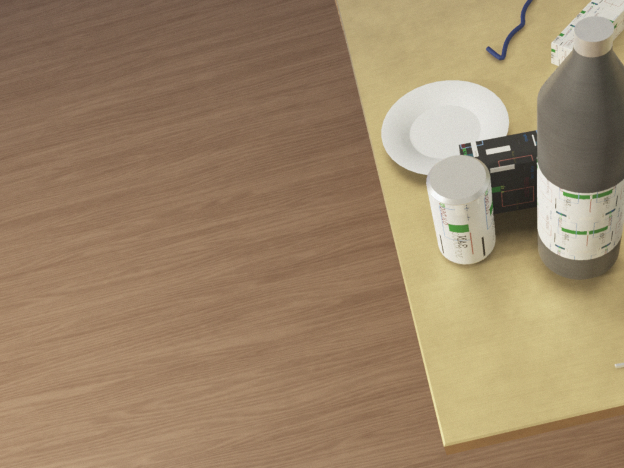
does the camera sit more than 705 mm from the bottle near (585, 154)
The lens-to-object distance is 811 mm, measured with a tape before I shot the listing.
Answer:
Yep.
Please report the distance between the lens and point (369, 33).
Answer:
Depth: 1421 mm.
